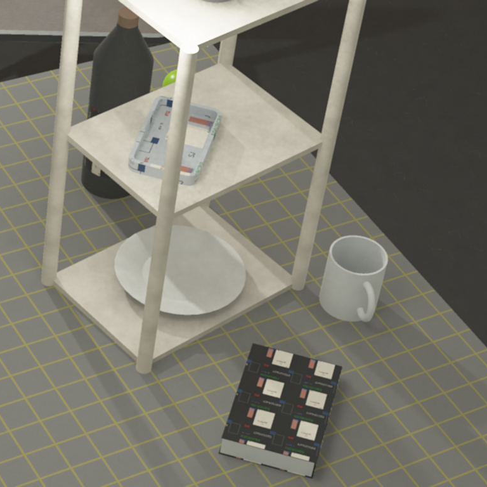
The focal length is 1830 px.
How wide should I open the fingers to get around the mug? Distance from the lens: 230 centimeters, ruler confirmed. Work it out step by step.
Depth ≈ 230.0 cm, as given
Opposite edges: (325, 272), (381, 284)
Size in pixels = √((381 − 325)² + (284 − 272)²) = 57 px
True size = depth × size in pixels / focal length = 230.0 × 57 / 1830 = 7.2 cm
